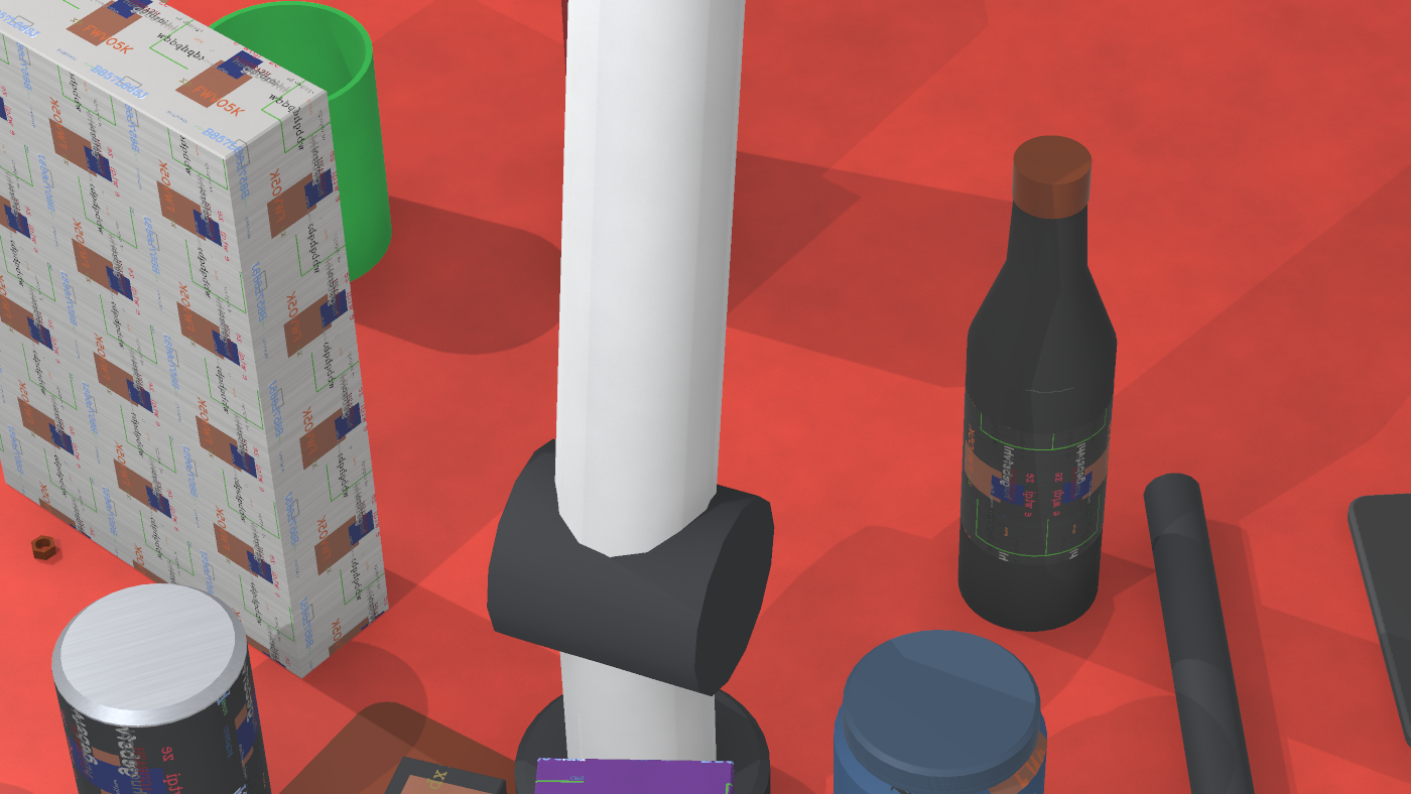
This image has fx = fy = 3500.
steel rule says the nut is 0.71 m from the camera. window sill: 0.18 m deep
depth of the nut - 0.71 m
